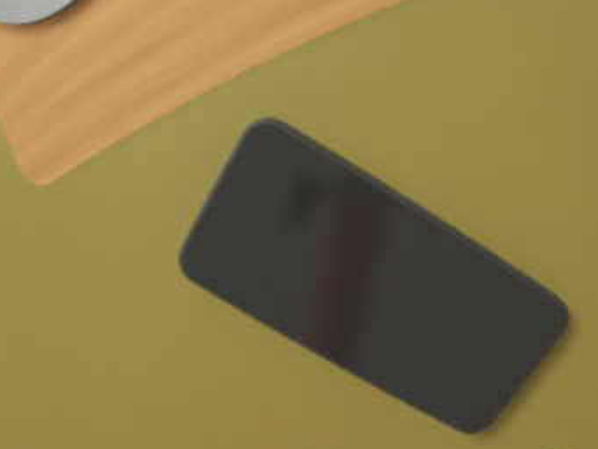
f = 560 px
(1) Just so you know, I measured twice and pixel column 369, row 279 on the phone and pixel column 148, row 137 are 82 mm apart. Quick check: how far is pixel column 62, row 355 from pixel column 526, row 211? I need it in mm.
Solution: 171 mm
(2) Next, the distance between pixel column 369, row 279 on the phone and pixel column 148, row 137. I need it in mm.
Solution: 82 mm
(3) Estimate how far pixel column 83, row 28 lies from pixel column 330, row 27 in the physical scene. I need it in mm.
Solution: 80 mm
